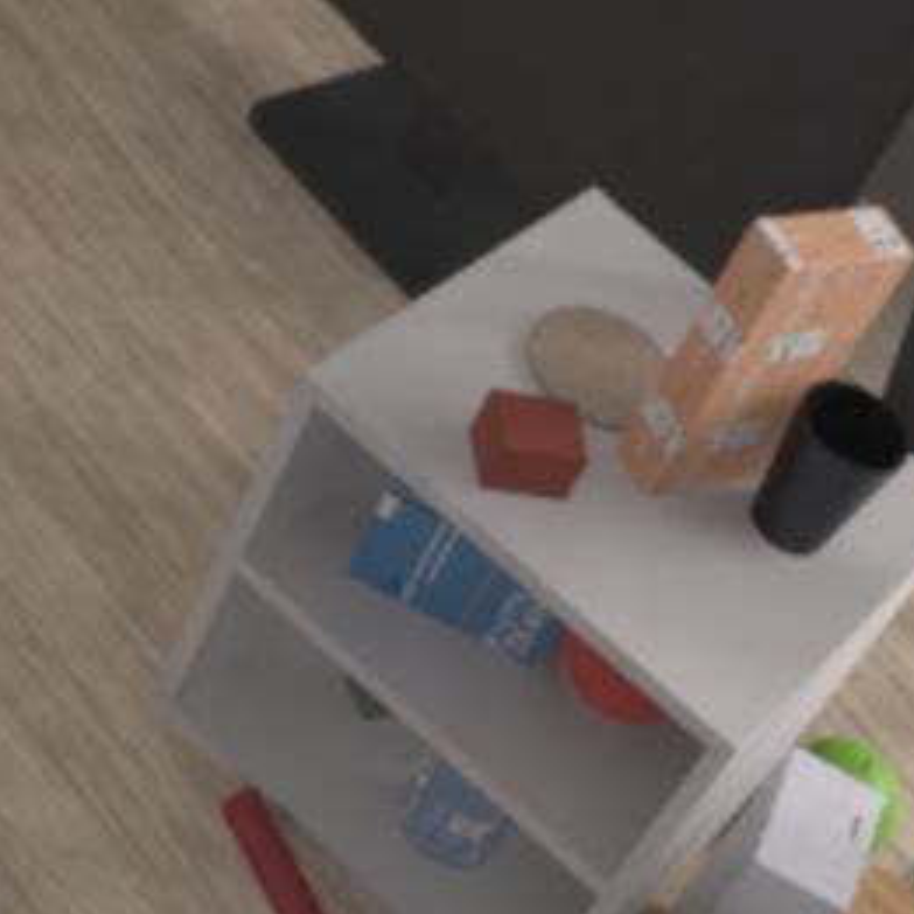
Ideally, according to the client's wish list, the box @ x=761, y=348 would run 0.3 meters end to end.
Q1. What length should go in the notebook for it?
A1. Roughly 0.19 meters.

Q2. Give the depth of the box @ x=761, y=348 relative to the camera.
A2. Its depth is about 1.27 meters.

